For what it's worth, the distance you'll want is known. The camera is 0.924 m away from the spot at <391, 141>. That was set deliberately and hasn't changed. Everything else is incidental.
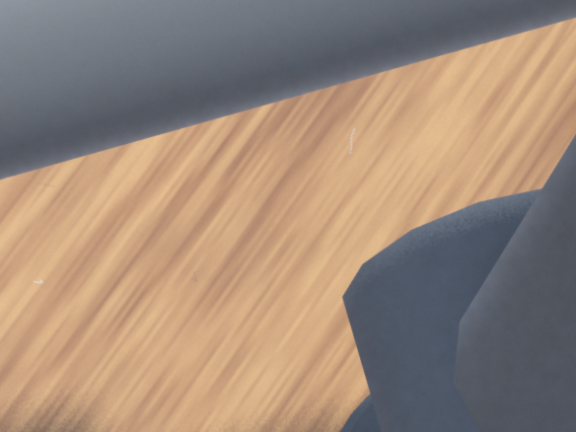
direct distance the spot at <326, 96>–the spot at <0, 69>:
0.495 m.
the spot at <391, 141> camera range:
0.924 m.
